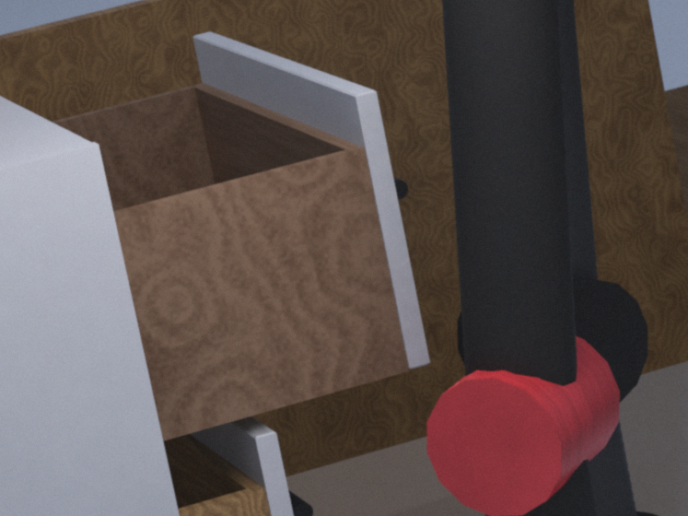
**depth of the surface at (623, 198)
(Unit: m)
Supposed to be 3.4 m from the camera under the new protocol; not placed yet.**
2.76 m.

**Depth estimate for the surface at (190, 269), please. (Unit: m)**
1.95 m.

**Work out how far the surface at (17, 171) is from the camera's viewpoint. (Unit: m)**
1.89 m.

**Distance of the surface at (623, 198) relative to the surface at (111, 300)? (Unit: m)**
0.9 m.

